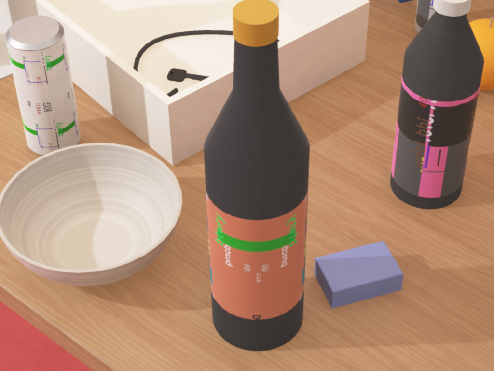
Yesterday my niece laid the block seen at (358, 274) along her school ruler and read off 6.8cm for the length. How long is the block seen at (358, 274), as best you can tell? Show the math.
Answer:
True size ≈ 6.8 cm (your figure)
There's nothing to calculate: the length is 6.8 cm.
